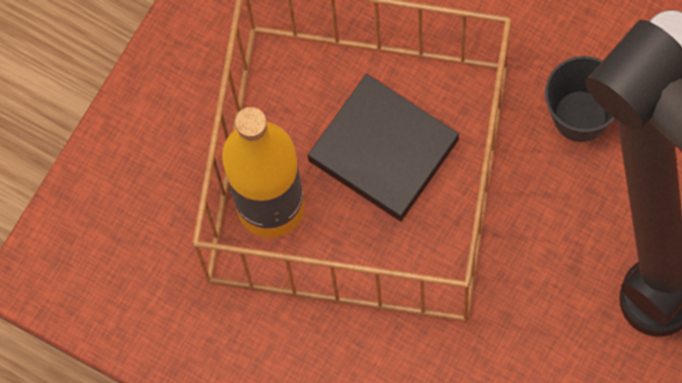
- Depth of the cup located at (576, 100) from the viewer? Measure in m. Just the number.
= 2.78
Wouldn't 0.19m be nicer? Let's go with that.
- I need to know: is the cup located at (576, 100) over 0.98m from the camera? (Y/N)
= Y.
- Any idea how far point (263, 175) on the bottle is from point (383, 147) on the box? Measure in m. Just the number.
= 0.23
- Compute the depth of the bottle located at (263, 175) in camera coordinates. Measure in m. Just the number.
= 2.53
